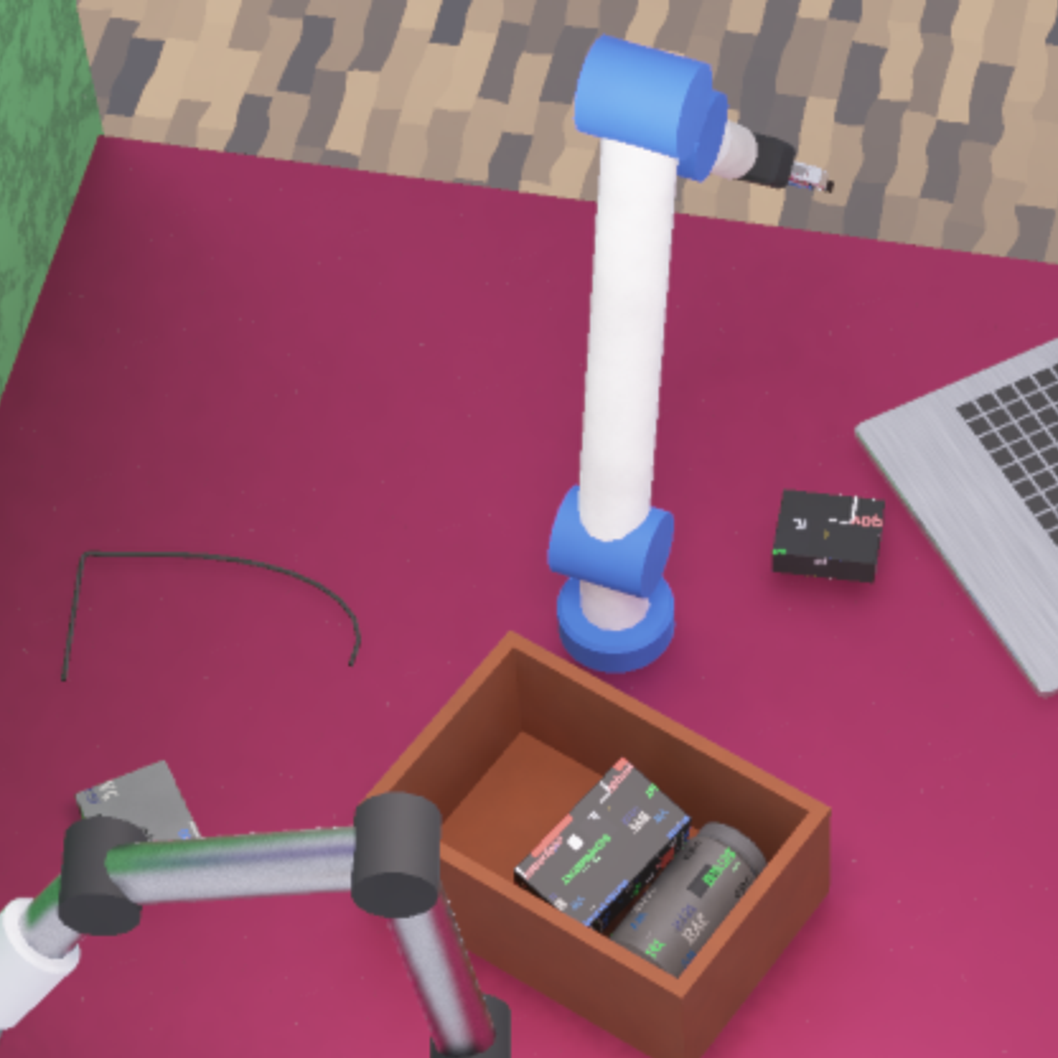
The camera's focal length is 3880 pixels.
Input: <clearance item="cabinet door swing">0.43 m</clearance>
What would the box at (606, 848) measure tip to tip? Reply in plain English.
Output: I'd say 0.12 m.
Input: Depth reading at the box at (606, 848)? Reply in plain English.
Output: 2.92 m, roughly.
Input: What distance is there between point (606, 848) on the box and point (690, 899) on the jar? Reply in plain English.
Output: ~0.08 m
